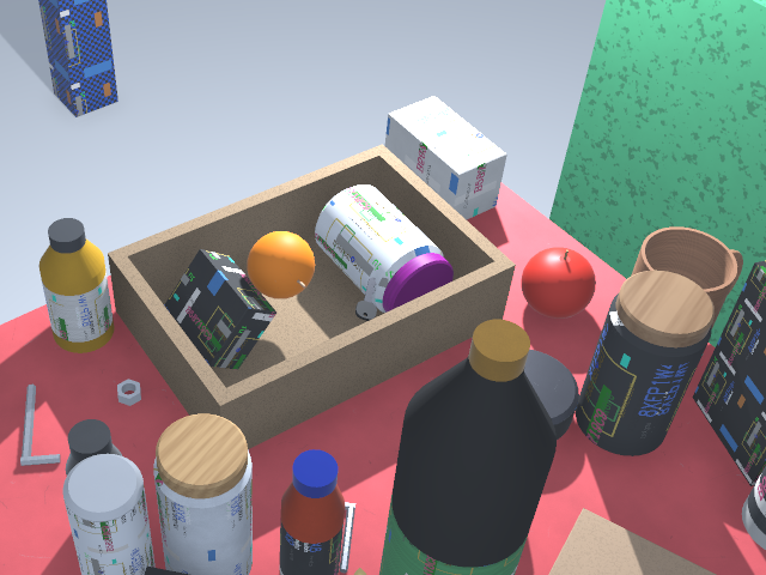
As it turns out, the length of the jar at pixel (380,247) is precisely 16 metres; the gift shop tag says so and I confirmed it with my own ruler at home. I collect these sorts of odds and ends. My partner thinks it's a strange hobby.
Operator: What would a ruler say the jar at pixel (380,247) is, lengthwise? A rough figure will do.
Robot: It looks closer to 0.13 metres, so I'd double-check that 16 metres.
